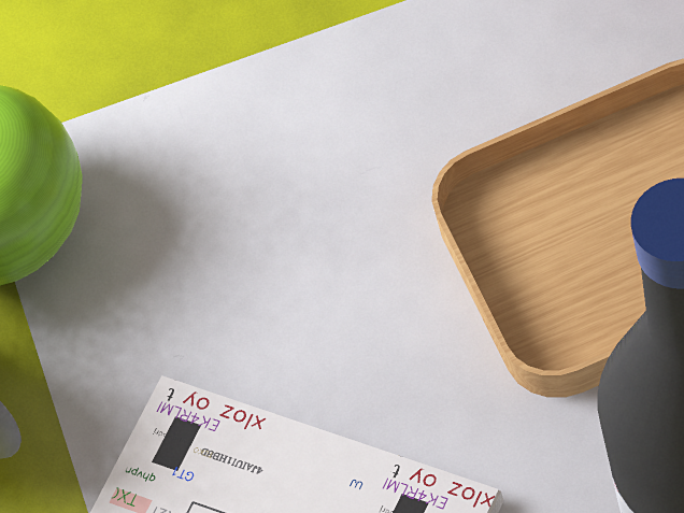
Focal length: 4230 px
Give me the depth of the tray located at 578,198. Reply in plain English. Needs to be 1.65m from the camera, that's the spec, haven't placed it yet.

The tray located at 578,198 sits 1.66m from the camera.

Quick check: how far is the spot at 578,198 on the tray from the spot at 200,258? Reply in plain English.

A string stretched from the spot at 578,198 on the tray to the spot at 200,258 would measure 0.15m.

